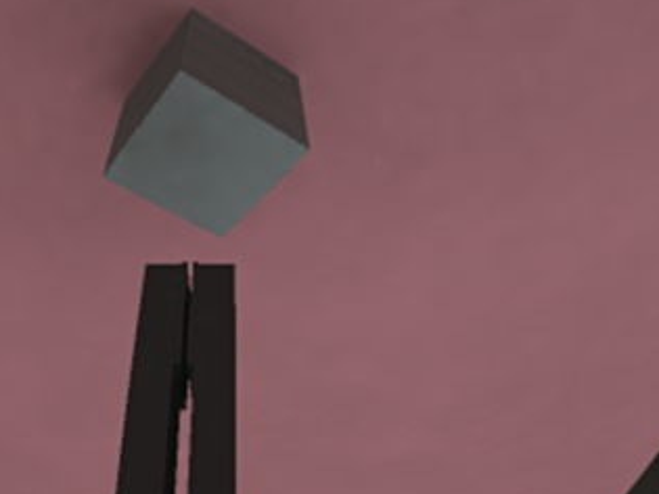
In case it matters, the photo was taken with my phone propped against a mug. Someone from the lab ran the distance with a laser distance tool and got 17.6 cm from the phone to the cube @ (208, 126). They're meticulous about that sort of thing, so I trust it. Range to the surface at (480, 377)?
The depth is 39.6 cm.
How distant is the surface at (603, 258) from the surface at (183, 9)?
I get 26.1 cm.
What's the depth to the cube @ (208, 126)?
That's 17.6 cm.
